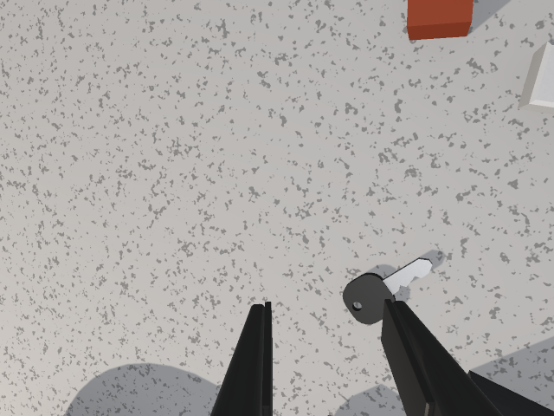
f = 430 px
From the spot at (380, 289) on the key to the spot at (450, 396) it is 4.6 in.
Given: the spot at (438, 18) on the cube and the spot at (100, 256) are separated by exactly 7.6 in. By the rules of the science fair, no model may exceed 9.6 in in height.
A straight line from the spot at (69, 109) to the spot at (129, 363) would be 5.5 in long.
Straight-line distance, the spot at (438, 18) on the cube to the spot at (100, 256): 7.6 in.
